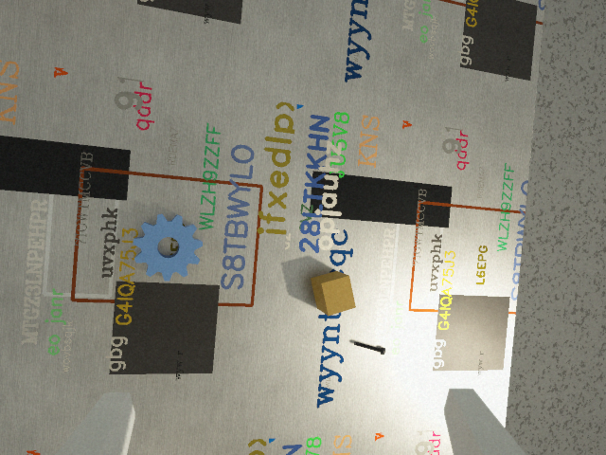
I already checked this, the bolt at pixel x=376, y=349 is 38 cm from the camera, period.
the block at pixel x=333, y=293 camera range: 34.5 cm
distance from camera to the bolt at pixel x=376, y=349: 38 cm
